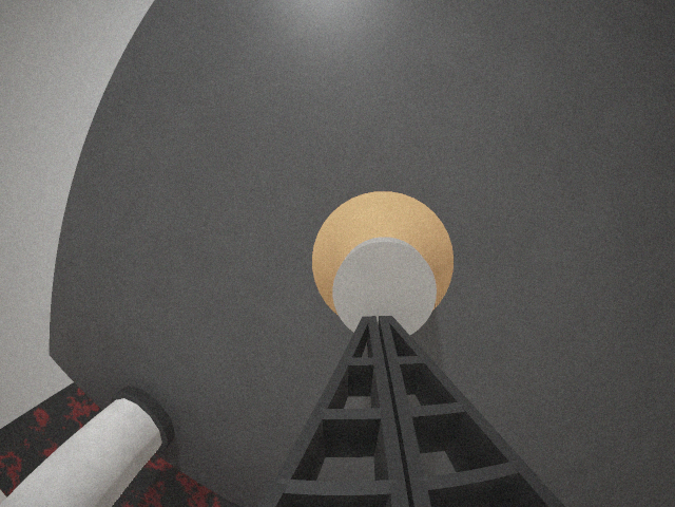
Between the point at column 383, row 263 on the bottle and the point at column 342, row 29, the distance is 225 millimetres.
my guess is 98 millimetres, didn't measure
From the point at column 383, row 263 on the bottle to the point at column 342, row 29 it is 225 millimetres.
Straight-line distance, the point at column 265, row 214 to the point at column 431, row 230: 160 millimetres.
